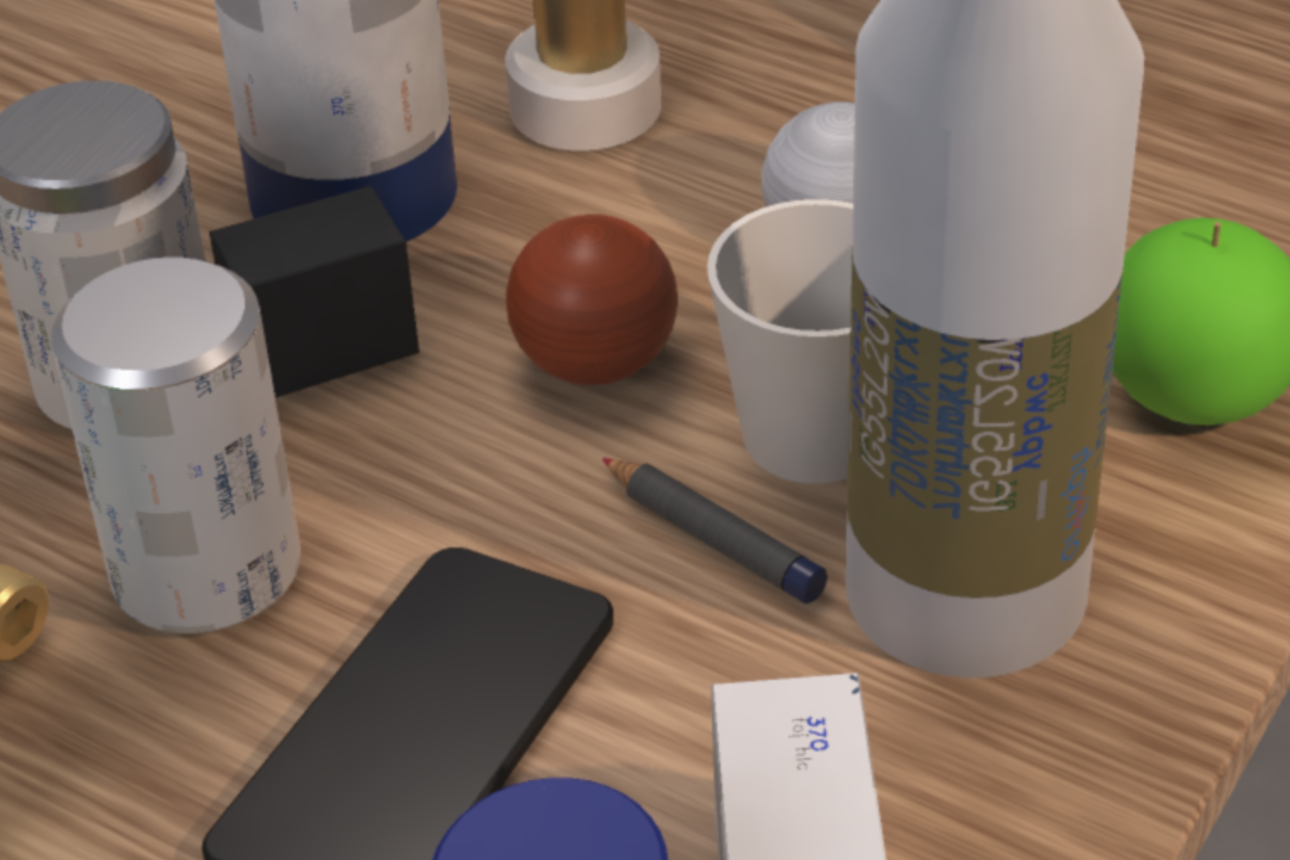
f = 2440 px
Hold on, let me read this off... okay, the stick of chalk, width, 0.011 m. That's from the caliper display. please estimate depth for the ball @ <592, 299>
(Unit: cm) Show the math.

Physical span ≈ 6.5 cm
Endpoints: (531, 359), (651, 239)
Span in pixels = sqrt((651 - 531)^2 + (359 - 239)^2) = 170 px
Distance from the camera = focal length * physical span / span in pixels = 2440 * 6.5 / 170 = 93.3 cm
